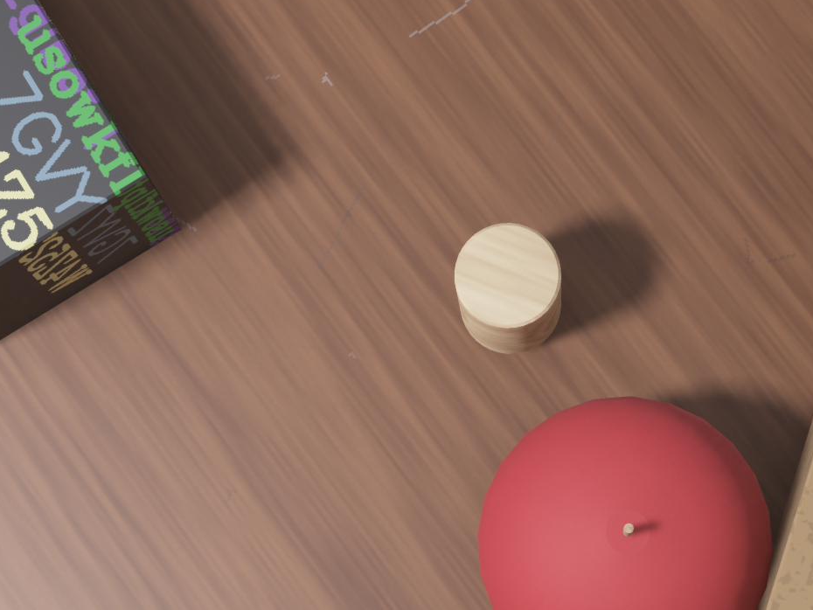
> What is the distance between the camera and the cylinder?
791mm
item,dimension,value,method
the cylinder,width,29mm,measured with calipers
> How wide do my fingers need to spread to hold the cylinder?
29mm
